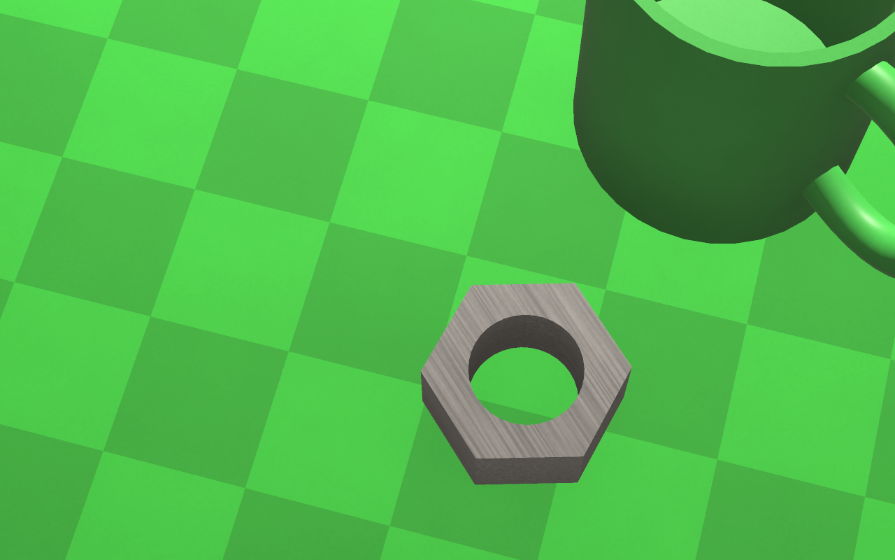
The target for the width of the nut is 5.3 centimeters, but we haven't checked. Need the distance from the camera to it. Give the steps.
Real size ≈ 4.3 cm
Opposite edges: (422, 385), (627, 381)
Size in pixels = √((627 - 422)² + (385 - 381)²) = 205 px
Focal length ≈ 1800 px
Depth = focal length × real size / size in pixels = 1800 × 4.3 / 205 = 37.8 cm
